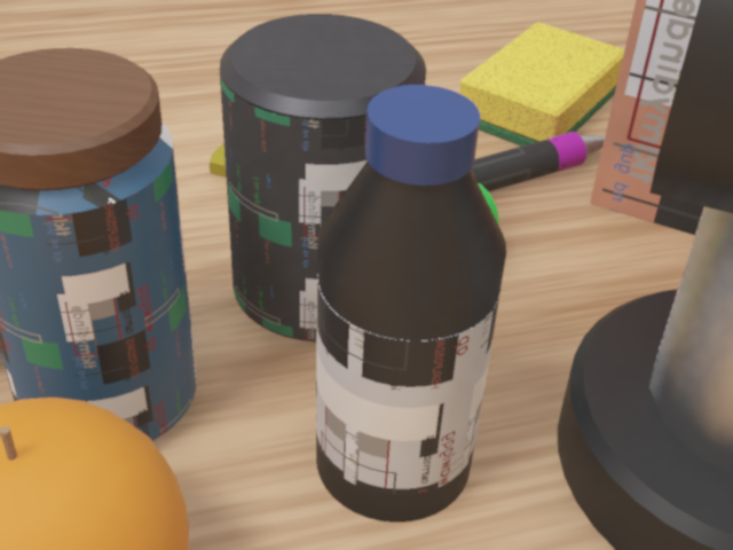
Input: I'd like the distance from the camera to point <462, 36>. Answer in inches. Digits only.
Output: 24
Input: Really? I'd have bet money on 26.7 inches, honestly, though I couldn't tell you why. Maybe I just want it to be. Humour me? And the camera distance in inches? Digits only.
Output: 24
